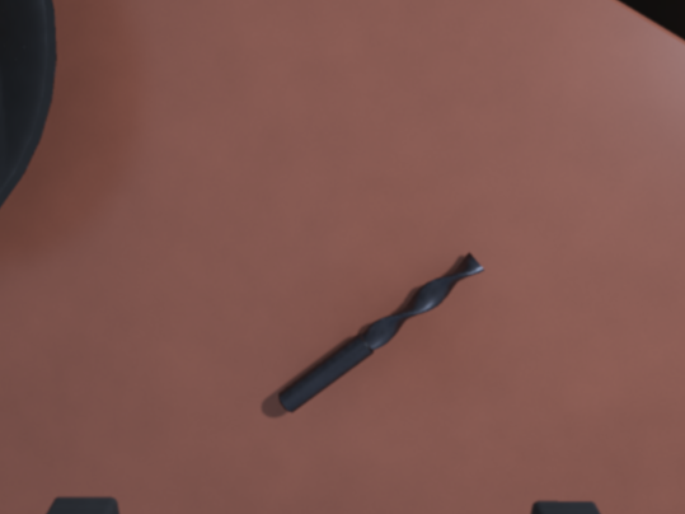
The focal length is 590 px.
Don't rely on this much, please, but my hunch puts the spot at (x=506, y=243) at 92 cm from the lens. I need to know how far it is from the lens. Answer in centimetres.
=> 22 cm
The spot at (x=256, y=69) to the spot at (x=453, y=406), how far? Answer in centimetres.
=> 15 cm
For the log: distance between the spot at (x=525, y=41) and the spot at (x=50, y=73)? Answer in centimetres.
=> 16 cm
